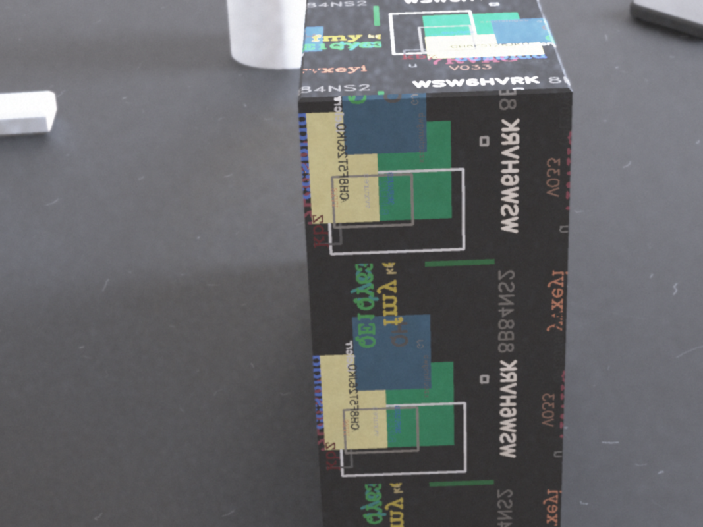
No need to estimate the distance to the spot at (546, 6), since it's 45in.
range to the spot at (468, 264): 18in
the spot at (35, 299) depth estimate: 30in
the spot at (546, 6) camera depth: 45in
